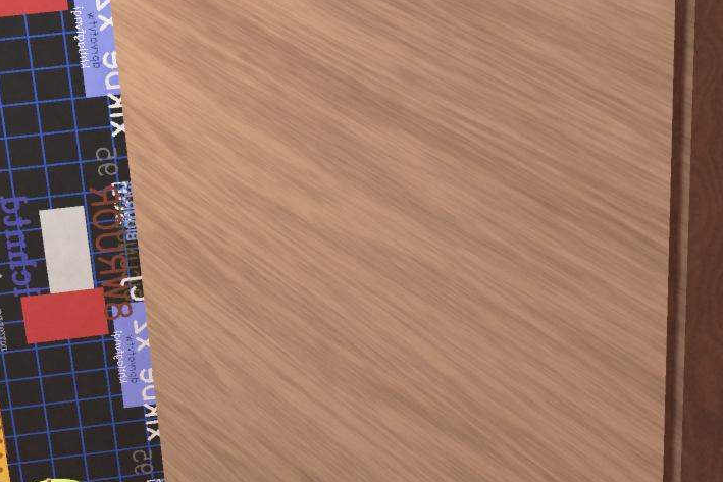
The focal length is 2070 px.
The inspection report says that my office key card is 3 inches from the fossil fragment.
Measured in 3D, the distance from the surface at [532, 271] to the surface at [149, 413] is 35 inches.
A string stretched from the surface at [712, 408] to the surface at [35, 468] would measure 39 inches.
